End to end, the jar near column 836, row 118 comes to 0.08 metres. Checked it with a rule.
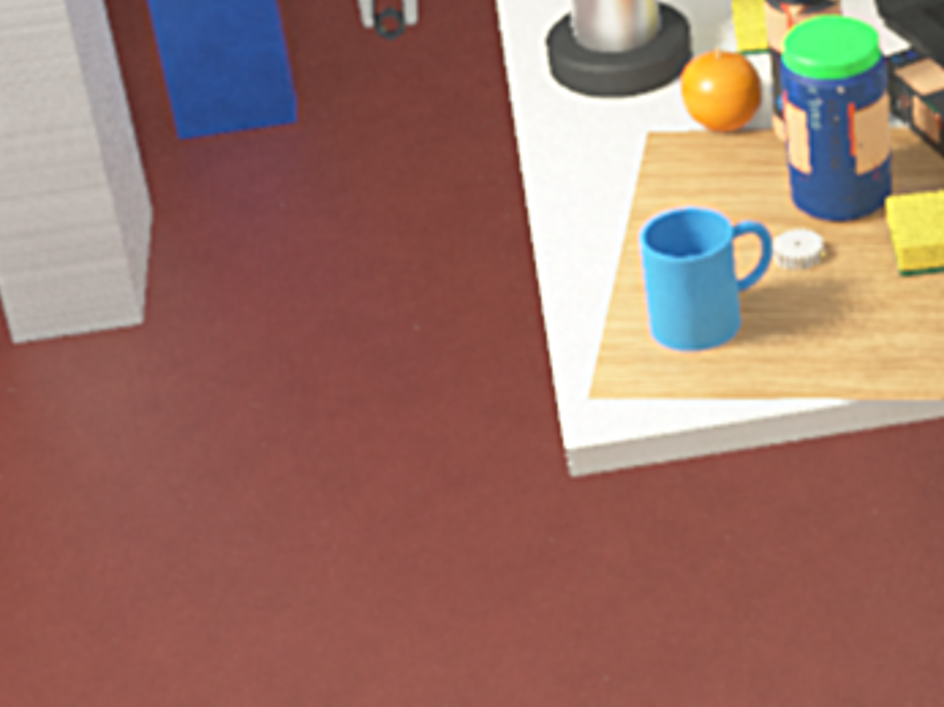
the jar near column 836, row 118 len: 0.08 metres.
